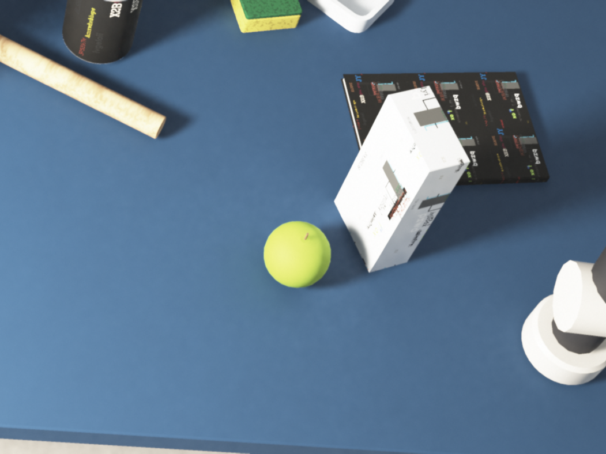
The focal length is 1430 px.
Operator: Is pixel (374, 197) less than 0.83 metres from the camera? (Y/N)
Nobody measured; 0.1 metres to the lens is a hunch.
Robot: N
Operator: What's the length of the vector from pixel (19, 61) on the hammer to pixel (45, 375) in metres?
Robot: 0.34
